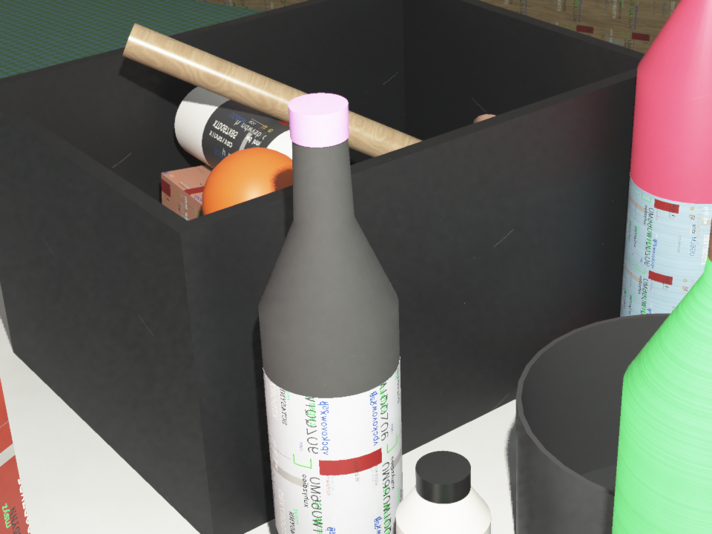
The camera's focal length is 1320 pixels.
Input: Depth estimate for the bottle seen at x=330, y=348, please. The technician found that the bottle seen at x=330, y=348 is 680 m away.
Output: 680 m can't be right. It looks like about 683 mm.
